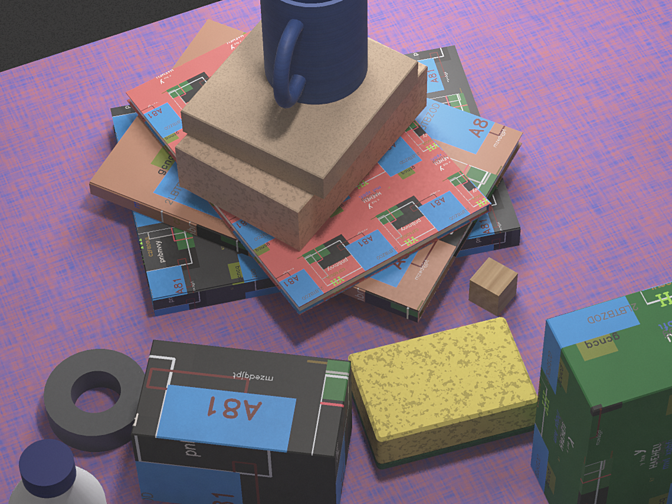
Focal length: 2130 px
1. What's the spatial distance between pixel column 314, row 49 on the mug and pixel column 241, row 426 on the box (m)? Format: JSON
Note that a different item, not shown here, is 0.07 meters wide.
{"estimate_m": 0.25}
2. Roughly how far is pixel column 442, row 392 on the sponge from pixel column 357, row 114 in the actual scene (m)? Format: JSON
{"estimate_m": 0.19}
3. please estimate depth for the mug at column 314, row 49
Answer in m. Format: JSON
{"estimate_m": 1.34}
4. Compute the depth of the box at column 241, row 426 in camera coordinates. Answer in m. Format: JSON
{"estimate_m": 1.27}
